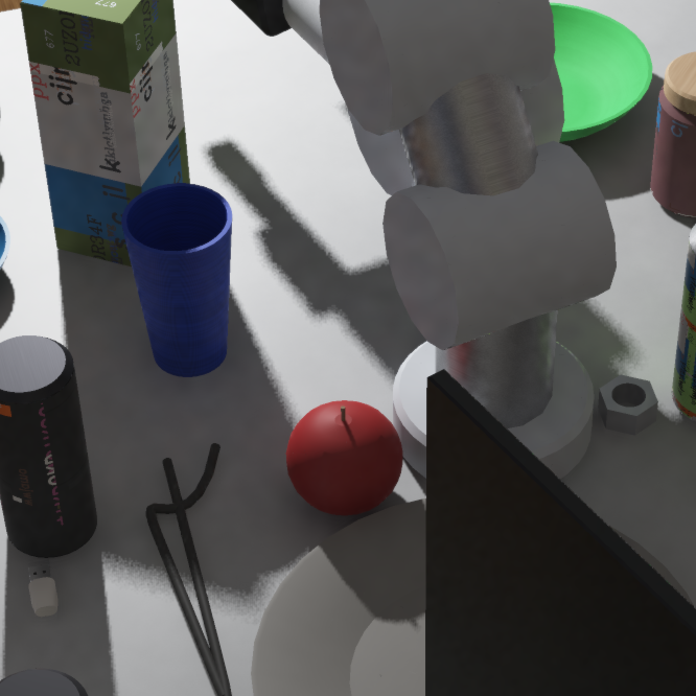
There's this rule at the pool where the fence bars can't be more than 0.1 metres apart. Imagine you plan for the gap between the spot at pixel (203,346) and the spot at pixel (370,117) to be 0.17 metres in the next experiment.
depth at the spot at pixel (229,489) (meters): 1.32
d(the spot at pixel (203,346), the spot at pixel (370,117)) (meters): 0.22
